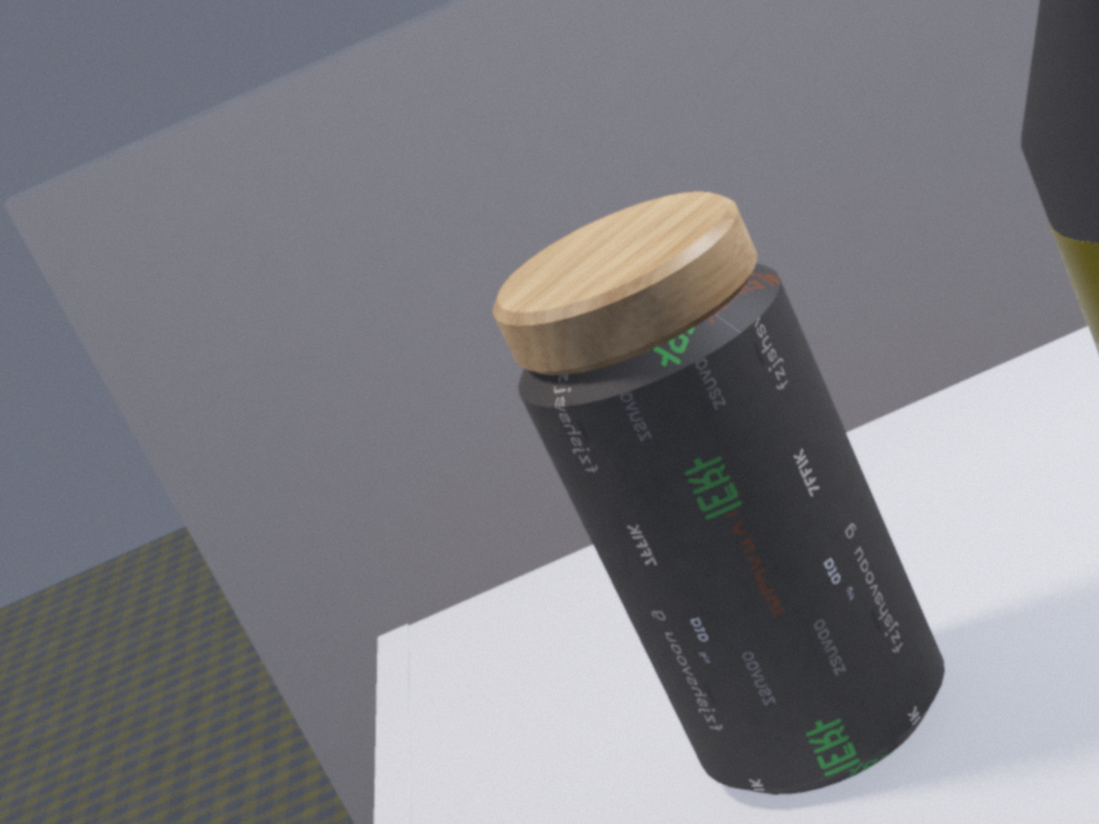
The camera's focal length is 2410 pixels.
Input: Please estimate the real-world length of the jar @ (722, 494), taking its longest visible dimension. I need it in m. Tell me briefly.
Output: I'd put the jar @ (722, 494) at 0.133 m.
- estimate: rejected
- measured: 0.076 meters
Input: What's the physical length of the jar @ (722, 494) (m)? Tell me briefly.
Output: That's given as 0.076 m.
